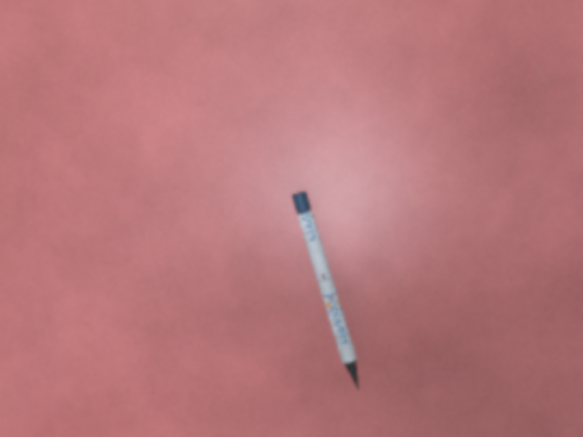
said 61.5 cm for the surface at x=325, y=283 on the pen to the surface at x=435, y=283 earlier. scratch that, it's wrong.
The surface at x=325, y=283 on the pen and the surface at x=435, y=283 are 6.4 cm apart.
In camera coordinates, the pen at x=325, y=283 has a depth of 36.8 cm.
